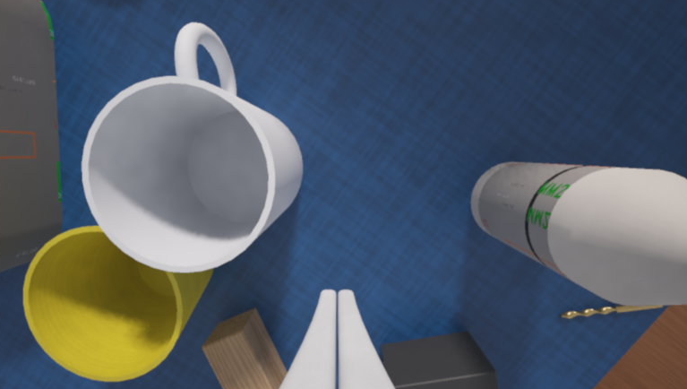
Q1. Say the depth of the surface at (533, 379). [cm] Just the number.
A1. 28.6

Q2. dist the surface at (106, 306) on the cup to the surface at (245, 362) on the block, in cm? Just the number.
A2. 10.4

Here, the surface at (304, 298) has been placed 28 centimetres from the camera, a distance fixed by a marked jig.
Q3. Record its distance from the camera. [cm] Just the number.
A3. 28

